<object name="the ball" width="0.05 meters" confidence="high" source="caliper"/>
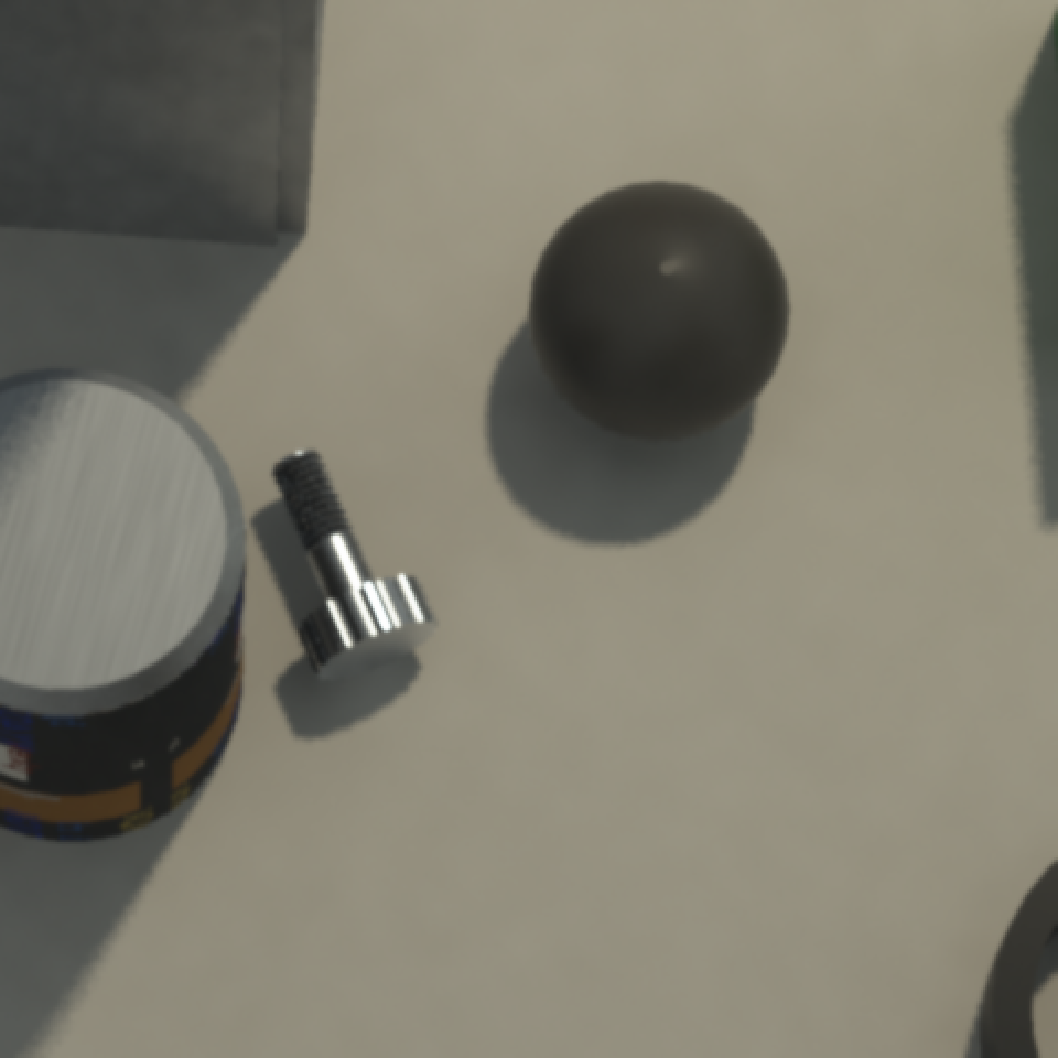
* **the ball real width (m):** 0.05
